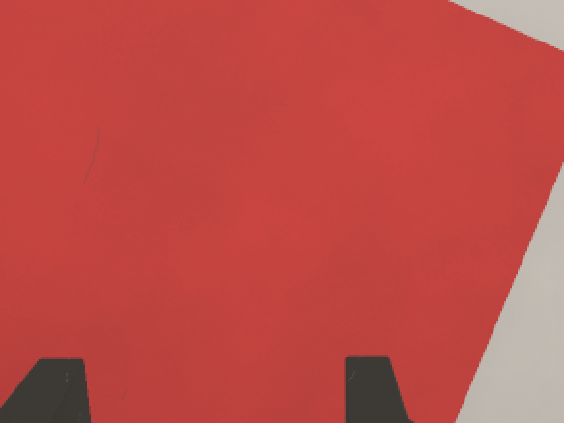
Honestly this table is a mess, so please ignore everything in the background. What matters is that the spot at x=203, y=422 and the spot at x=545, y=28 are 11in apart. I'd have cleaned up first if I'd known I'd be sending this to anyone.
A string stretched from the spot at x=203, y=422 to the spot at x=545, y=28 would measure 11in.
